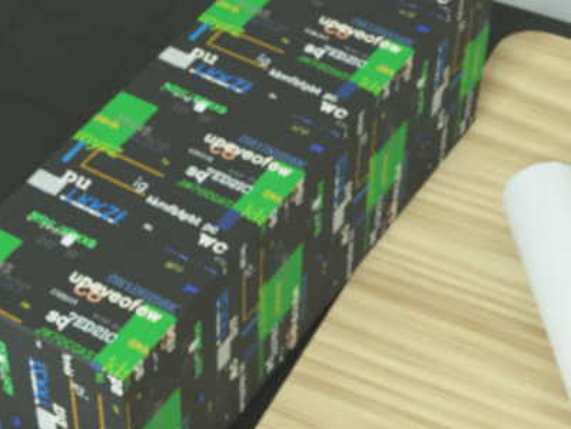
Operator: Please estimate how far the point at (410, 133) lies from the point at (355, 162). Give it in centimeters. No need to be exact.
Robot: approximately 4 cm
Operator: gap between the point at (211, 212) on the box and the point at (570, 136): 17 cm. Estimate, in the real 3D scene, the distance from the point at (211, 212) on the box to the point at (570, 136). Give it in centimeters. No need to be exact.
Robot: 17 cm
